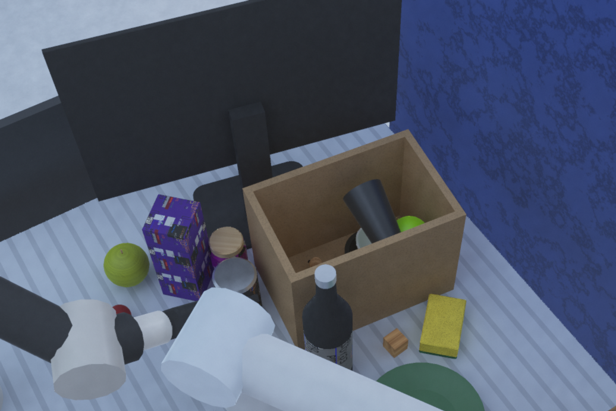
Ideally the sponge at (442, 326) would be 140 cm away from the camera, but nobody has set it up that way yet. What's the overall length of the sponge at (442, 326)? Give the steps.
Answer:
Depth: about 153.4 cm
Edge pixels: (437, 355), (447, 296)
Span in pixels = sqrt((447 - 437)^2 + (355 - 296)^2) = 60 px
Focal length: about 900 px
True span = depth * span in pixels / focal length = 153.4 * 60 / 900 = 10.2 cm
